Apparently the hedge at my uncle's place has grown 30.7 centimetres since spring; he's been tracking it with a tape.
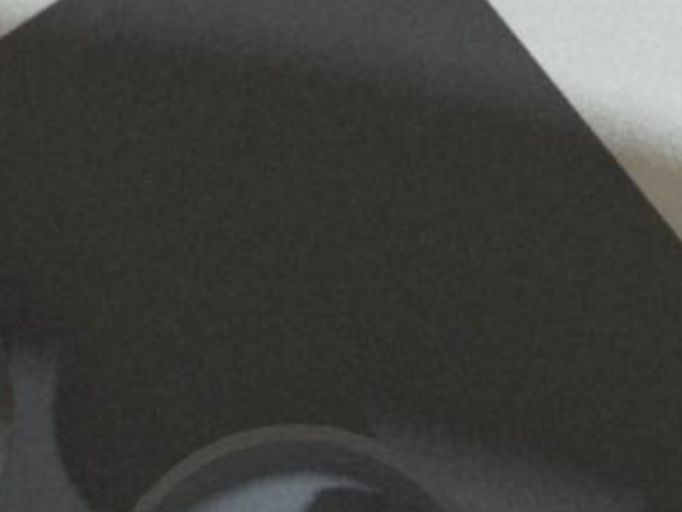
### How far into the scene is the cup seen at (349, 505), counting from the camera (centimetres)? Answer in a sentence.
The depth is 25.1 cm.

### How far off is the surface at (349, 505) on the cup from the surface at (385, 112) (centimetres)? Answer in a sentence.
I'd say 11.2 cm.

